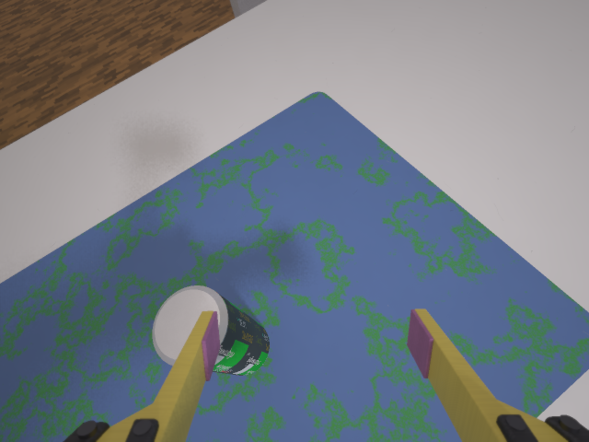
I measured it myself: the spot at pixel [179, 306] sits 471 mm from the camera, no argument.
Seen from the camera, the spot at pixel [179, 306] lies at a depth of 471 mm.
